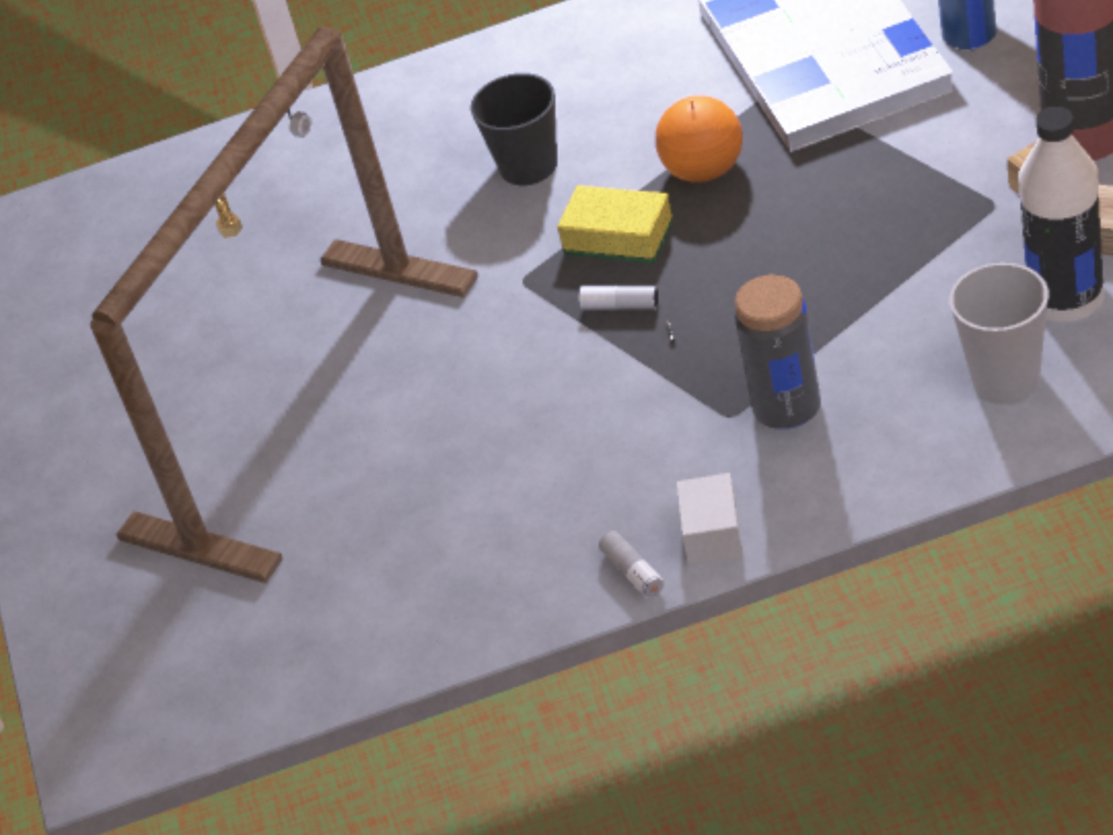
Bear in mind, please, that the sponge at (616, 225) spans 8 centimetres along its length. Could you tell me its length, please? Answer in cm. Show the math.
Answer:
True size ~ 8.0 cm (your figure)
There's nothing to calculate: the length is 8.0 cm.
